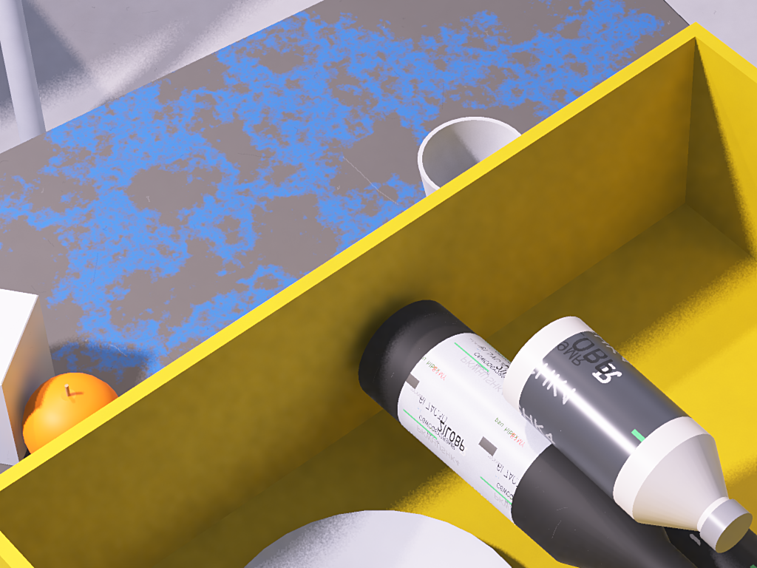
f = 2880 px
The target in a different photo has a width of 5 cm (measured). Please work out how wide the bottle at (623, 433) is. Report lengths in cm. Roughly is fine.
Approximately 7 cm.

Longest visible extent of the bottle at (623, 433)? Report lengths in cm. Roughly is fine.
I'd put the bottle at (623, 433) at 17 cm.

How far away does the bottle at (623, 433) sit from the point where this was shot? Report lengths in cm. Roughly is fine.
Looks like 169 cm.

